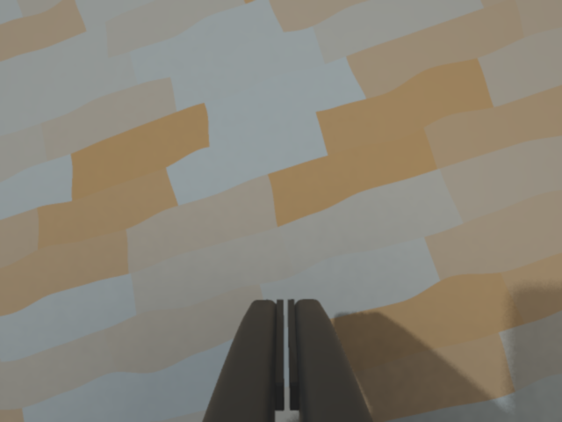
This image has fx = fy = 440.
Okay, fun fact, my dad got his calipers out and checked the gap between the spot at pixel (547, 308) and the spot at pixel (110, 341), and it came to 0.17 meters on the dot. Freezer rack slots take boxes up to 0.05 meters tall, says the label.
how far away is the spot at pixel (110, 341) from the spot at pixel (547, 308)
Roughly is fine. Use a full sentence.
From the spot at pixel (547, 308) to the spot at pixel (110, 341) it is 0.17 meters.
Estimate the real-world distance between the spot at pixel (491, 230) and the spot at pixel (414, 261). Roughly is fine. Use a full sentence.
The straight-line distance between the spot at pixel (491, 230) and the spot at pixel (414, 261) is 0.03 meters.
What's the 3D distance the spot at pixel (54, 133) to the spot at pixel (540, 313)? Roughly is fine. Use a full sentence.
From the spot at pixel (54, 133) to the spot at pixel (540, 313) it is 0.22 meters.
